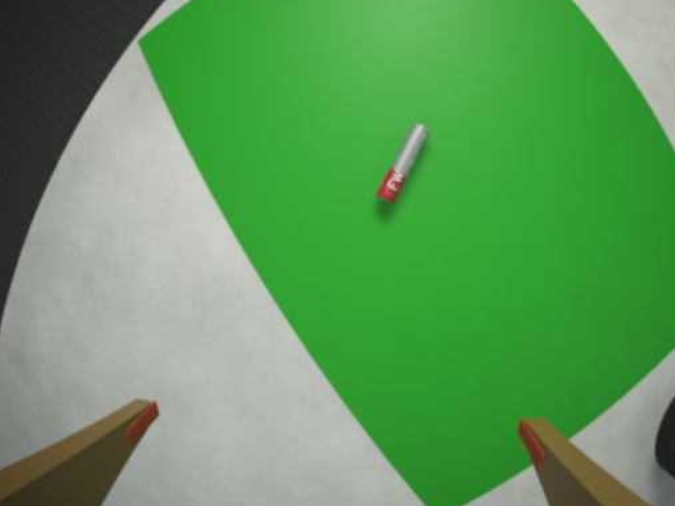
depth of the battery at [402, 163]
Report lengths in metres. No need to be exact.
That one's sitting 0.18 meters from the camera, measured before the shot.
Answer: Using the given value, 0.18 meters.
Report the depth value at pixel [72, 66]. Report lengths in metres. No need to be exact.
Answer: The camera is 1.23 meters from pixel [72, 66].
